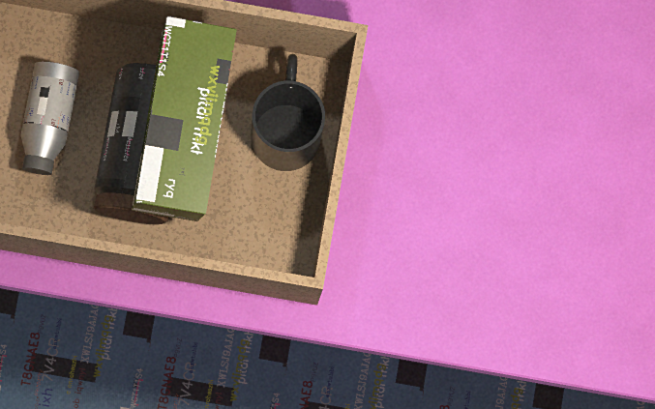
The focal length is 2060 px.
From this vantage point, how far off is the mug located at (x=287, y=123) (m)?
2.08 m.
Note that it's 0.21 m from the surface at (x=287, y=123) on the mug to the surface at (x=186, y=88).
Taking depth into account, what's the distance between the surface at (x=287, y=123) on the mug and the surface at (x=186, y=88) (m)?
0.21 m.
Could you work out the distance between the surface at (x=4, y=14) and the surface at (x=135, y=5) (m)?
0.17 m.
